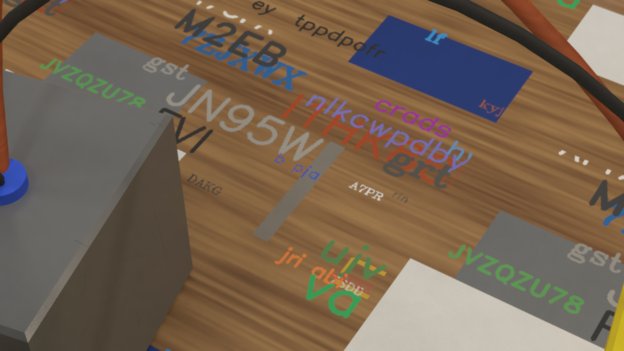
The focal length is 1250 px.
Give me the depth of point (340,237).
21.8 inches.
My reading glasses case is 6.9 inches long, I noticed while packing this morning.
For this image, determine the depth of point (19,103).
18.7 inches.
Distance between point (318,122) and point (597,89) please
12.6 inches.
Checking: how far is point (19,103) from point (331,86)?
7.4 inches.
